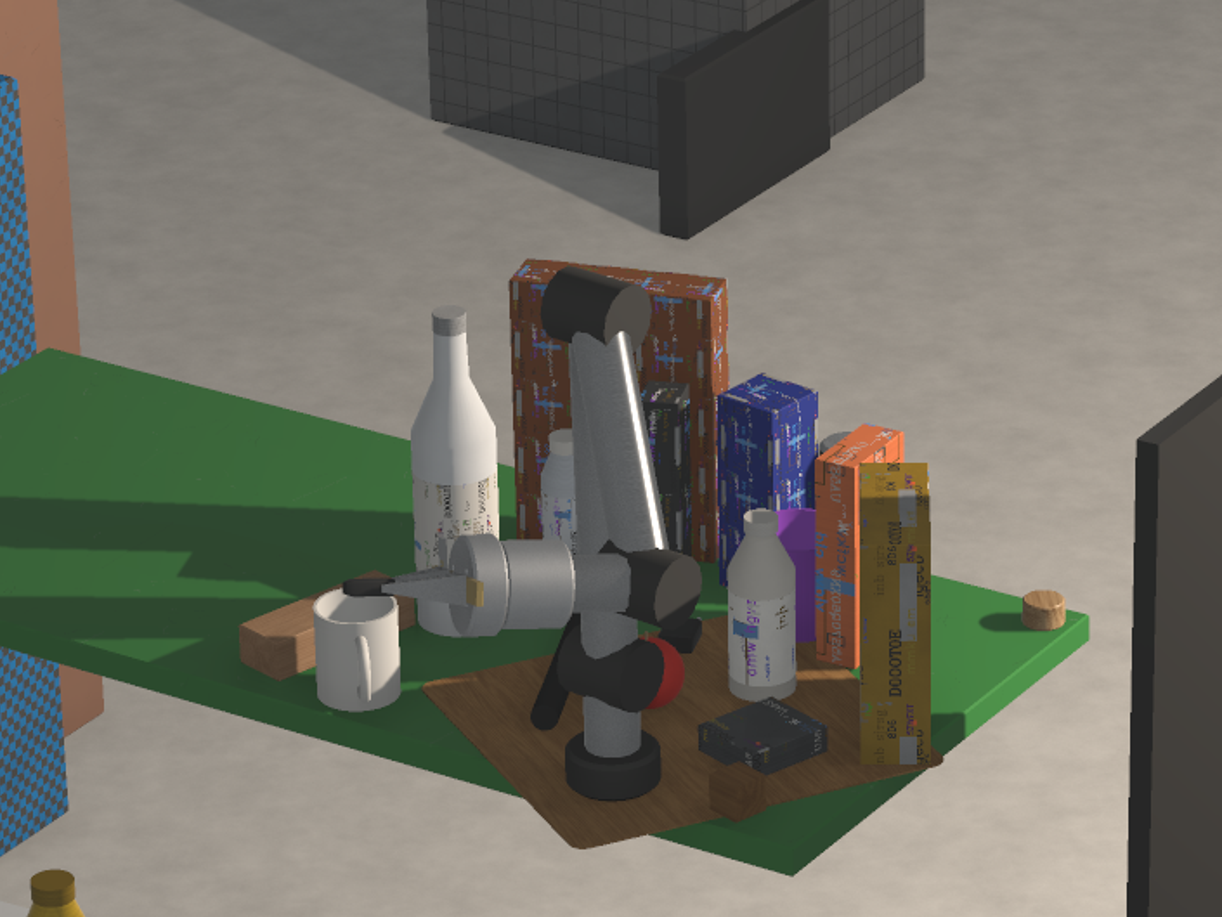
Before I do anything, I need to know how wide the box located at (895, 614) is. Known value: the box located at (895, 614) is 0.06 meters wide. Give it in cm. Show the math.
True size ~ 6.0 cm (from the question)
Answer: 6.0 cm
